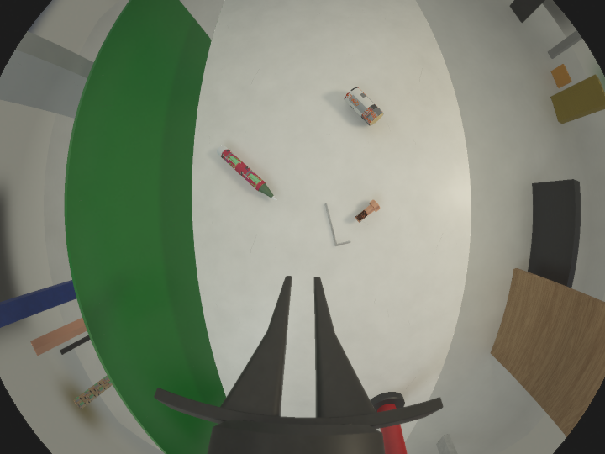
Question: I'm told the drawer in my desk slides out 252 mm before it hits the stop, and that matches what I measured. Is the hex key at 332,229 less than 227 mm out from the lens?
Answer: Nope.

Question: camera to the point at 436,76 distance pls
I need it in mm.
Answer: 280 mm.

